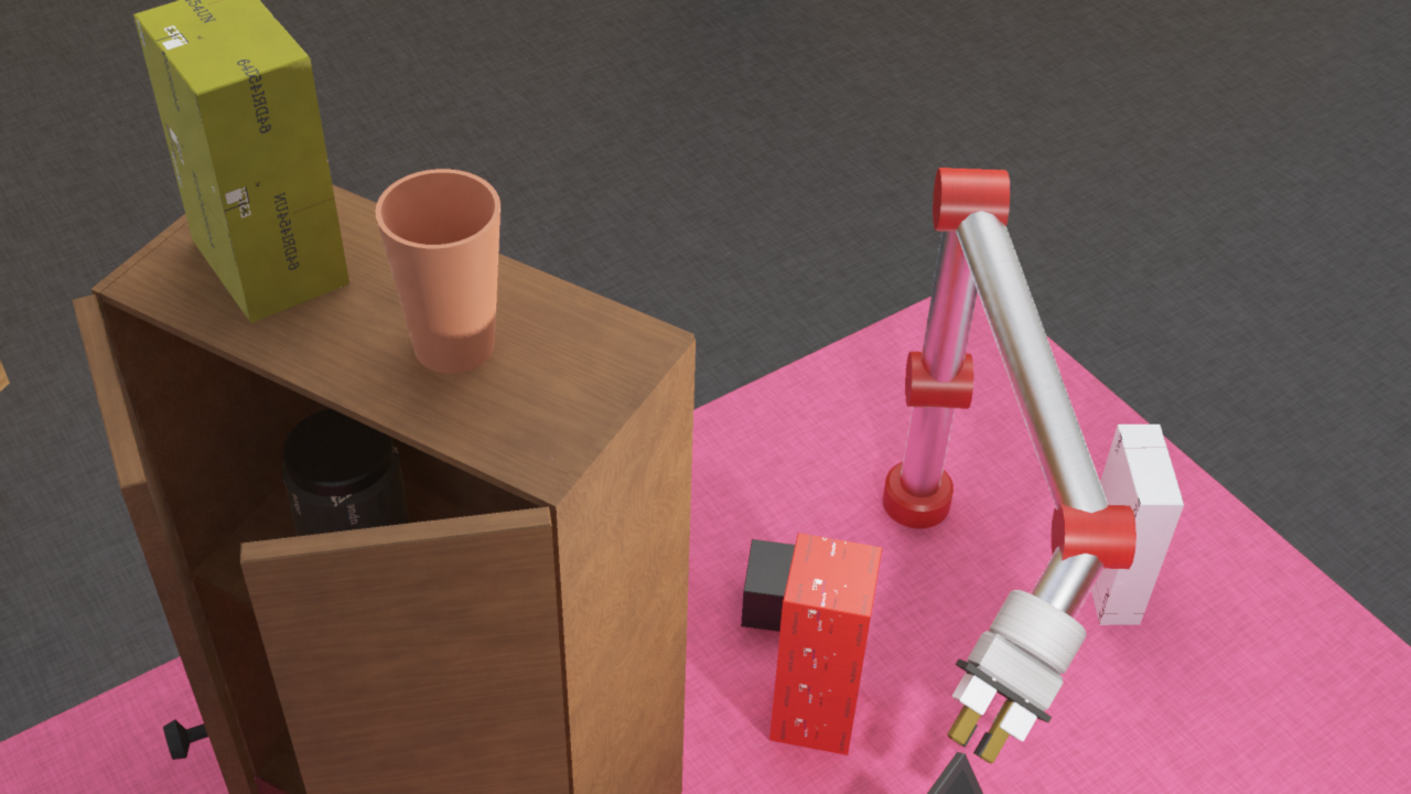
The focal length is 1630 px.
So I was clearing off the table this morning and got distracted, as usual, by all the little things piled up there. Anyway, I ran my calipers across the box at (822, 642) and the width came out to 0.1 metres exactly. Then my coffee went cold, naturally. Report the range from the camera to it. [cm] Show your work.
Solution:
Actual size = 10.0 cm (your figure)
Edge pixels: (779, 636), (864, 650)
Apparent size = sqrt((864 - 779)**2 + (650 - 636)**2) = 86 px
Depth = focal length * actual size / apparent size = 1630 * 10.0 / 86 = 189.5 cm
